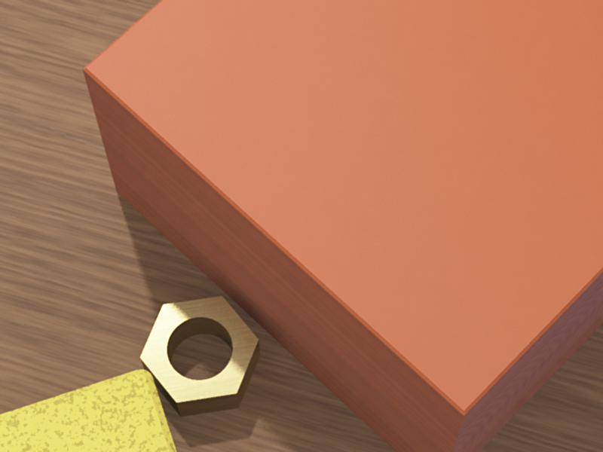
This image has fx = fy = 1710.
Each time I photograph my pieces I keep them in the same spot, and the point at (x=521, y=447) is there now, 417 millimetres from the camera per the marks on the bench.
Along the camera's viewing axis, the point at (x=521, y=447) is 417 millimetres out.
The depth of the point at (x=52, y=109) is 452 millimetres.
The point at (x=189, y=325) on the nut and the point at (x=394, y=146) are 81 millimetres apart.
